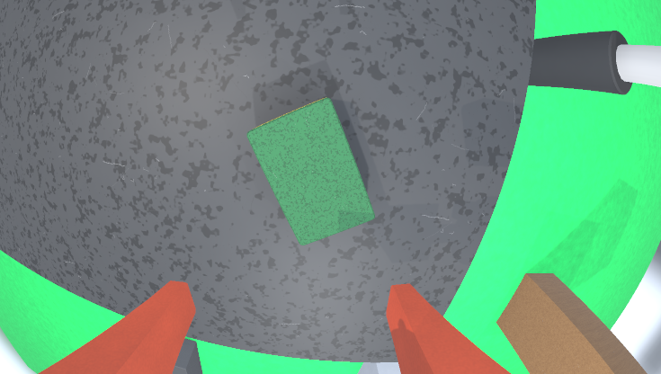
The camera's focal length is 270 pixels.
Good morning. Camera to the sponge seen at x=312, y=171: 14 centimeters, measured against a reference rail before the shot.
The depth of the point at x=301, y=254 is 18.5 centimeters.
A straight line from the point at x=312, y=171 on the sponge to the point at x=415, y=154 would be 7.1 centimeters long.
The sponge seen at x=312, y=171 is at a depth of 14 centimeters.
